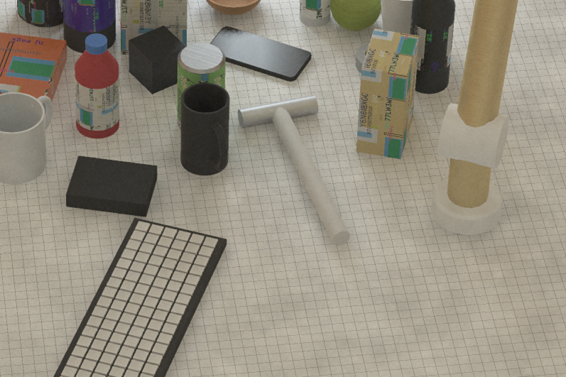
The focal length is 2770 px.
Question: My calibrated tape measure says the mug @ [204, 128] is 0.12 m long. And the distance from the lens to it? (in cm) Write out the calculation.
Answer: Real size ≈ 12.0 cm (your figure)
Opposite edges: (203, 174), (205, 83)
Size in pixels = √((205 − 203)² + (174 − 83)²) = 91 px
Depth = focal length × real size / size in pixels = 2770 × 12.0 / 91 = 365.3 cm
